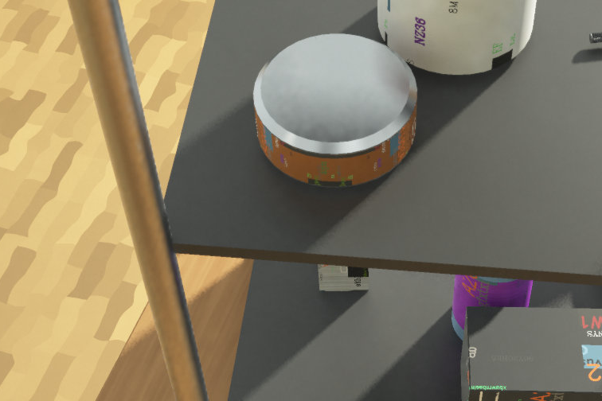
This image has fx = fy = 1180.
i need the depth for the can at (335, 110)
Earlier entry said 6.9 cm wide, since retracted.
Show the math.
Physical span ≈ 8.2 cm
Edge pixels: (255, 110), (416, 110)
Span in the image = 416 − 255 = 161 px
Distance = focal length × physical span / span in the image = 1180 × 8.2 / 161 = 60.1 cm
